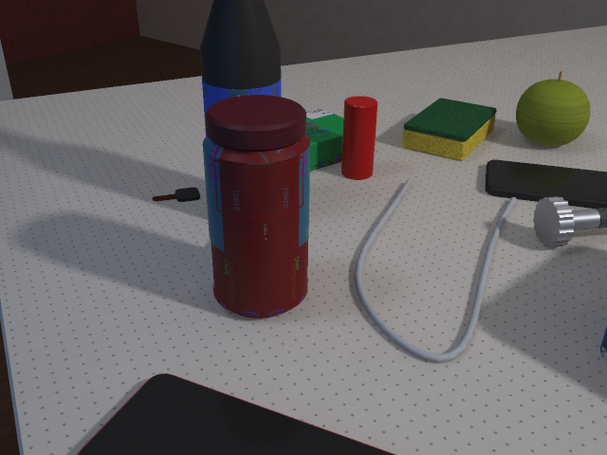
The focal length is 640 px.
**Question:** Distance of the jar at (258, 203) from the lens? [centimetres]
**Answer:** Relative to the camera, the jar at (258, 203) sits at a depth of 36.5 centimetres.

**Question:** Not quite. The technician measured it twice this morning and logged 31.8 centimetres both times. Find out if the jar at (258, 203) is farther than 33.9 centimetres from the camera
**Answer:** No

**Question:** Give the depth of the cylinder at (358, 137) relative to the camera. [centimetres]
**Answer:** The distance from the camera to the cylinder at (358, 137) is 50.1 centimetres.

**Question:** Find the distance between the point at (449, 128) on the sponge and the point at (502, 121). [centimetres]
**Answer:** A string stretched from the point at (449, 128) on the sponge to the point at (502, 121) would measure 11.3 centimetres.

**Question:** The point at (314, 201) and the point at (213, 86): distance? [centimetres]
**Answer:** The direct distance between the point at (314, 201) and the point at (213, 86) works out to 12.6 centimetres.

